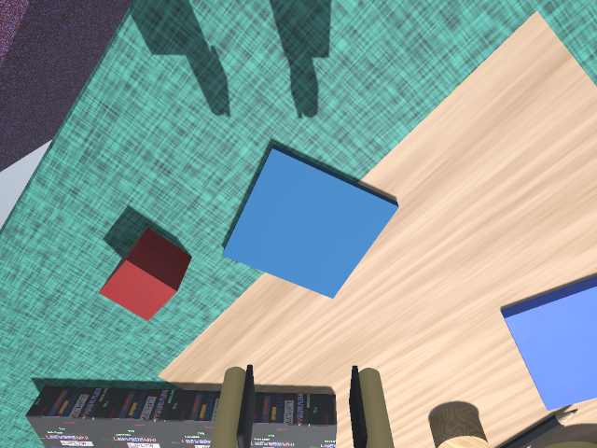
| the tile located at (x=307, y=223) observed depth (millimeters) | 213 |
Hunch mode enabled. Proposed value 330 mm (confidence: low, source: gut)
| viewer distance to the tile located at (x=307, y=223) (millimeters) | 213 |
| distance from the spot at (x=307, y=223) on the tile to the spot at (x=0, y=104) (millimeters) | 576 |
